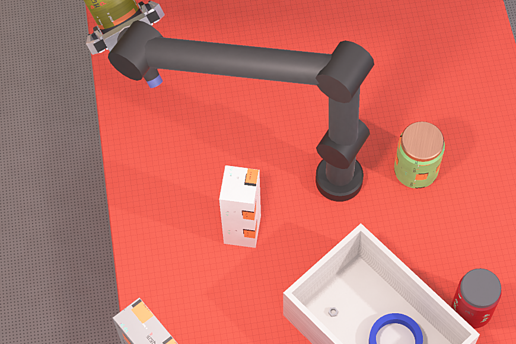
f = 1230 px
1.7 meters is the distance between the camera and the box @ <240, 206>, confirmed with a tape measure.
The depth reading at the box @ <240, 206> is 1.7 meters.
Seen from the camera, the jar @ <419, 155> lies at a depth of 1.8 meters.
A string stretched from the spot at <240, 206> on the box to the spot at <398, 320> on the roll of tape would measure 0.3 meters.
